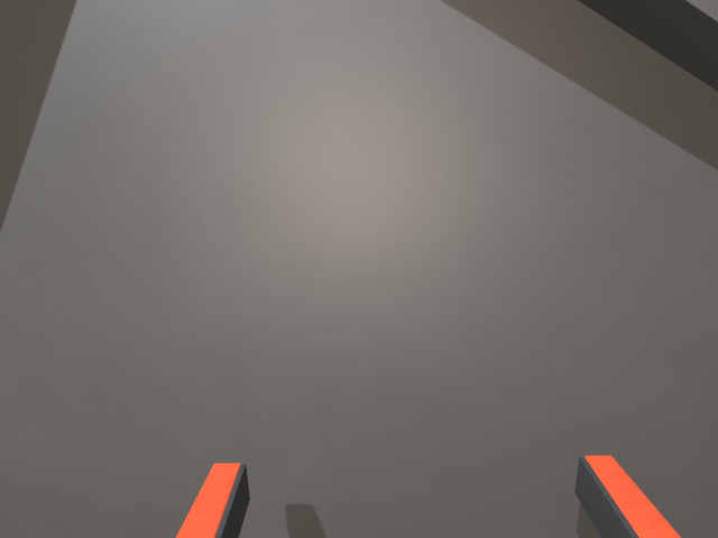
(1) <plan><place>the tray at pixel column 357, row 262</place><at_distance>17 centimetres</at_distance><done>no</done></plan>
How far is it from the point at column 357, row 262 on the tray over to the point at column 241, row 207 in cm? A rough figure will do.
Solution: 3 centimetres
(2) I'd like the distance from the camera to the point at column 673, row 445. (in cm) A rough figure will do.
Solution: 14 centimetres
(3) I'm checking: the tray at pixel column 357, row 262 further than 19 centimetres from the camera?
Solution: no
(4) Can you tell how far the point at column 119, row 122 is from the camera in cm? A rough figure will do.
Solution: 11 centimetres
